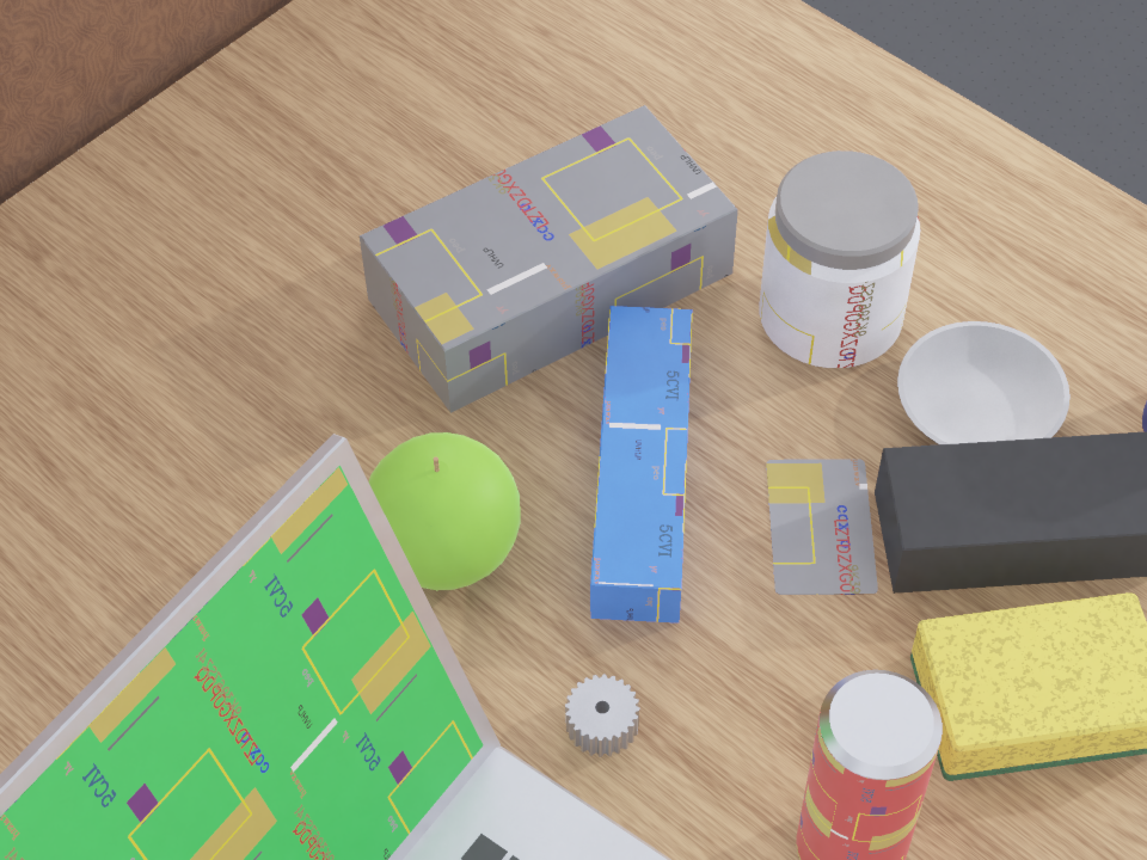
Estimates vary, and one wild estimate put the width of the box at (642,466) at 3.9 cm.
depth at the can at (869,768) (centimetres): 87.3
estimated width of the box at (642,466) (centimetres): 4.5
